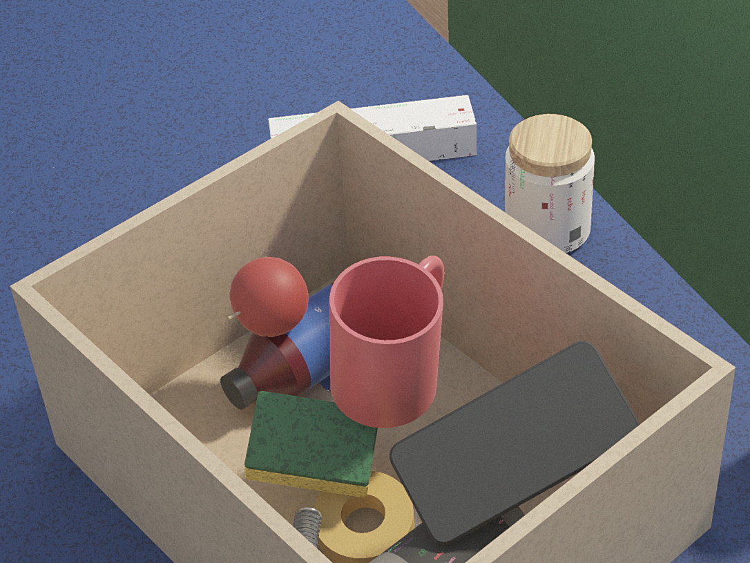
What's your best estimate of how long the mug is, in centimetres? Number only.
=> 12.2
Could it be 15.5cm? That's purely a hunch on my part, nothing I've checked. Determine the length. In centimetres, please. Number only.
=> 12.2
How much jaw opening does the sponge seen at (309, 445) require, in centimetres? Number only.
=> 6.3
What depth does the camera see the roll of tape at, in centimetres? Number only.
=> 111.7
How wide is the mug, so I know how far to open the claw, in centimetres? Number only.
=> 7.5
